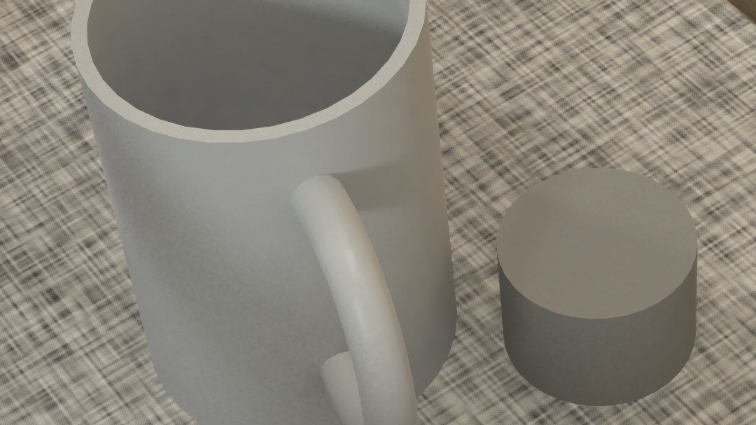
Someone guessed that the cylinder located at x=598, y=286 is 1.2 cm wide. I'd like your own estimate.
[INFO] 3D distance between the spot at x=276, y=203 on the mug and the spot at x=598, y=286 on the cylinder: 7.4 cm
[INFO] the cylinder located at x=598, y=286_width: 3.8 cm
